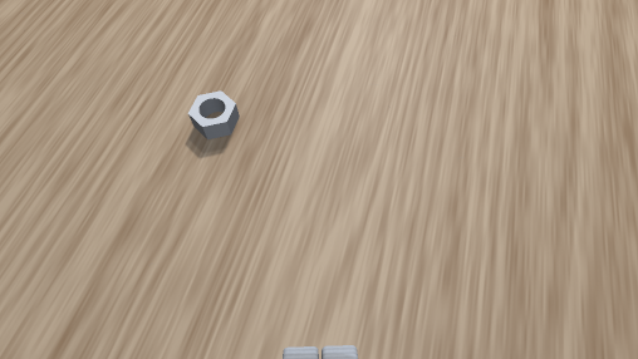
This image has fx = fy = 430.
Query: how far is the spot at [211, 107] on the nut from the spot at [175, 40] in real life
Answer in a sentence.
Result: The straight-line distance between the spot at [211, 107] on the nut and the spot at [175, 40] is 7.8 cm.
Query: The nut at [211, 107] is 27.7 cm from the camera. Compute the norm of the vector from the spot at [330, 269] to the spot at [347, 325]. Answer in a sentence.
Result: As the crow flies, the spot at [330, 269] to the spot at [347, 325] is 2.9 cm.
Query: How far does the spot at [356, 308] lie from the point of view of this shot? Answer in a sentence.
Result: Seen from the camera, the spot at [356, 308] lies at a depth of 21.8 cm.
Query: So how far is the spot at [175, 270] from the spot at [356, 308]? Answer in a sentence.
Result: In the real scene, the spot at [175, 270] and the spot at [356, 308] are separated by 9.6 cm, point to point.
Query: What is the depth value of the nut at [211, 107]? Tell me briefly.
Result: The nut at [211, 107] sits 27.7 cm from the camera.
